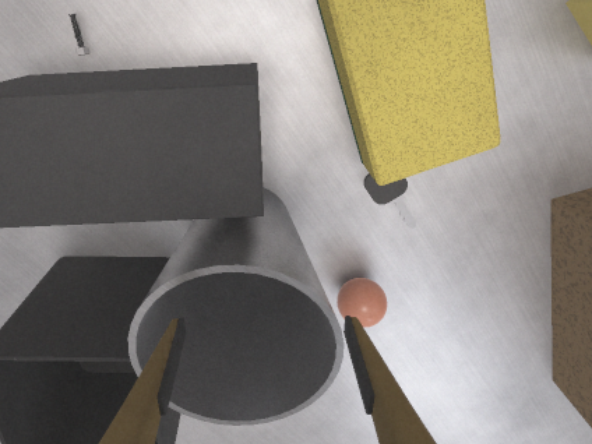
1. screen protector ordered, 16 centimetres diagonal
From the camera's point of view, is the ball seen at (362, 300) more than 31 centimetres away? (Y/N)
N
